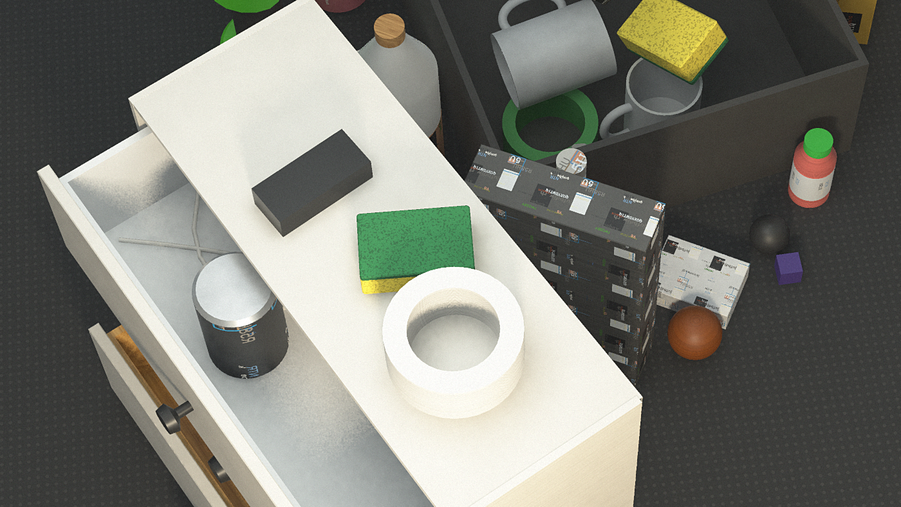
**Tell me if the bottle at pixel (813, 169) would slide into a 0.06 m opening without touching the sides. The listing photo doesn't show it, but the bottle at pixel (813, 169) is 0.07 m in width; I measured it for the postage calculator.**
No.

